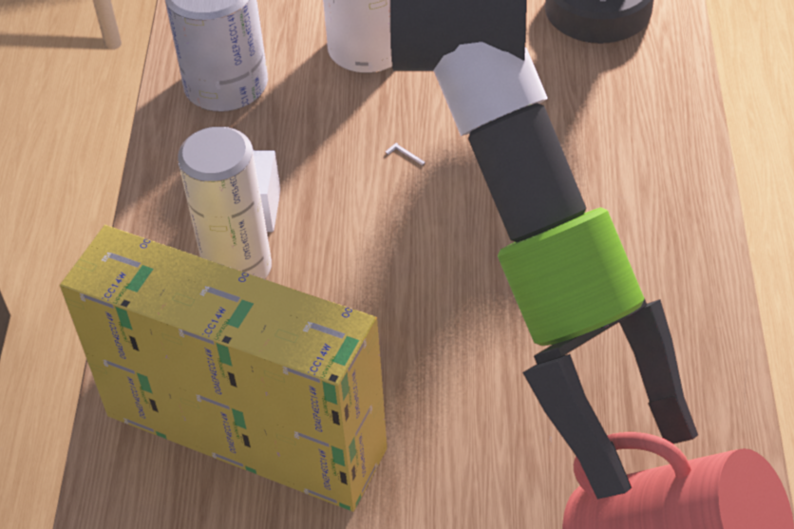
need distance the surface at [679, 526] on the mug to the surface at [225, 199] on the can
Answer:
39 cm
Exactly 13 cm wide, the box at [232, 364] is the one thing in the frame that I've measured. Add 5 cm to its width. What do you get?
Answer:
18 cm
